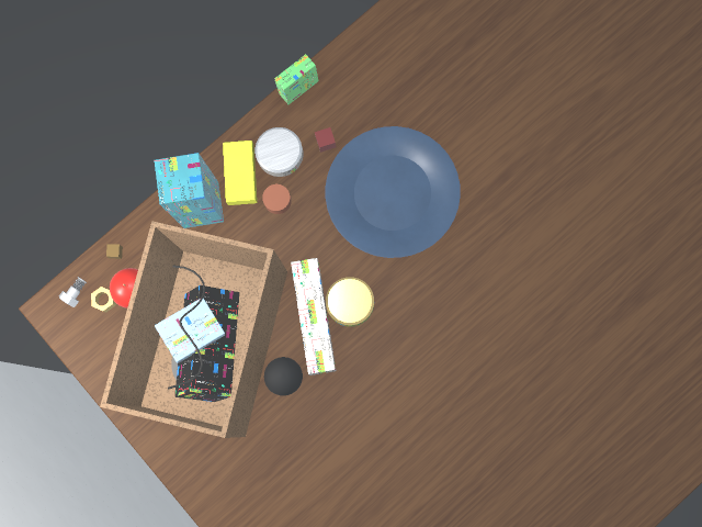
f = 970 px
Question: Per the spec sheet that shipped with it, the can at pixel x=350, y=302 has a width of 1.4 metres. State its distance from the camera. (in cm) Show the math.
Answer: 1.4 metres can't be right, so I'll go by the picture.
Physical size ~ 8.2 cm
Opposite edges: (326, 301), (373, 301)
Size in pixels = 373 - 326 = 47 px
Depth = focal length * physical size / size in pixels = 970 * 8.2 / 47 = 169.2 cm
